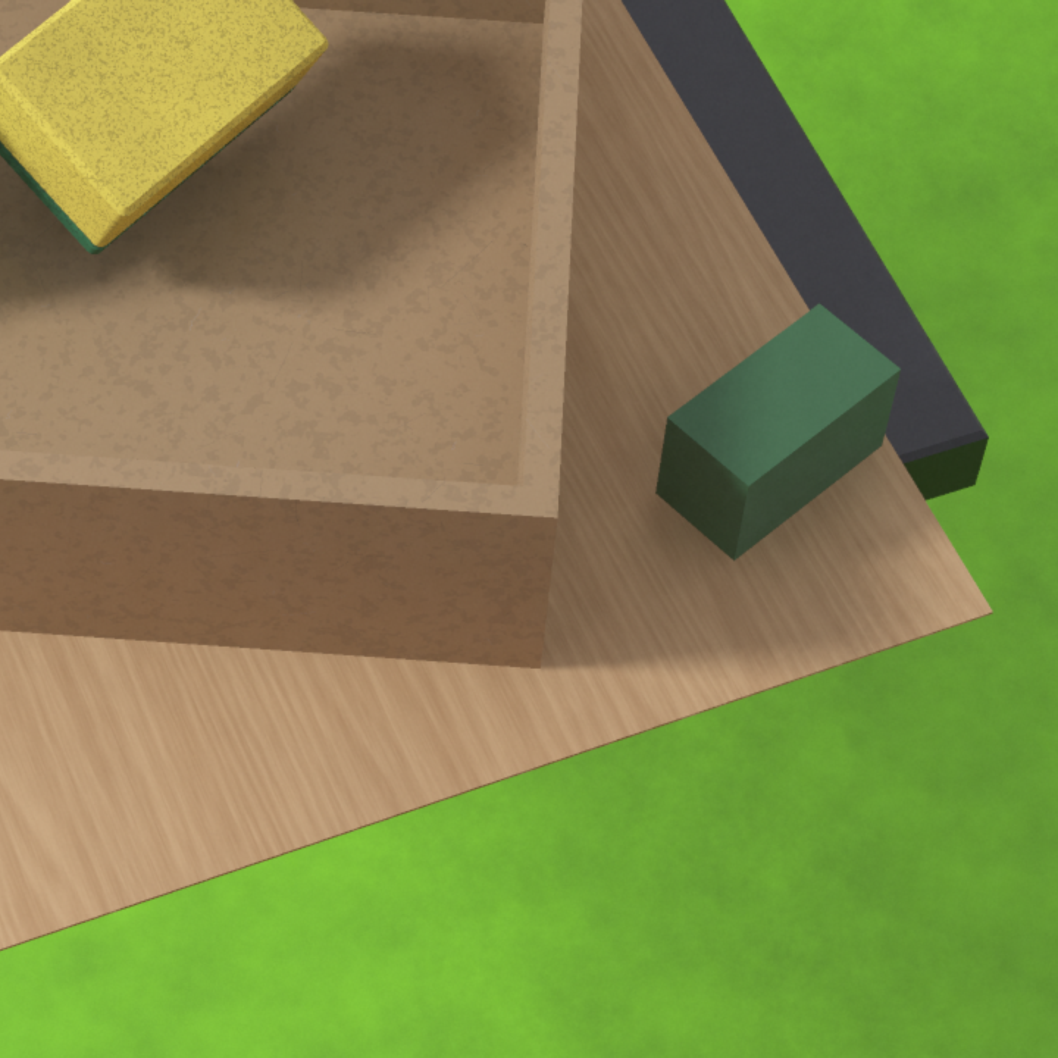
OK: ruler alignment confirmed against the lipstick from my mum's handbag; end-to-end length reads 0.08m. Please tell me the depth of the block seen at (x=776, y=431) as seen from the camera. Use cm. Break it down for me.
Real span ≈ 7.5 cm
Opposite edges: (674, 509), (877, 351)
Span in pixels = √((877 − 674)² + (509 − 351)²) = 257 px
Focal length ≈ 3310 px
Depth = focal length × real span ÷ span in pixels = 3310 × 7.5 ÷ 257 = 96.6 cm
